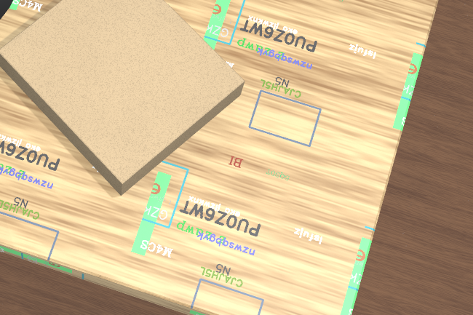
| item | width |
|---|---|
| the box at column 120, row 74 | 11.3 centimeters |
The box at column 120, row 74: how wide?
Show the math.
True size = 11.3 cm (as stated)
There's nothing to calculate: the width is 11.3 cm.
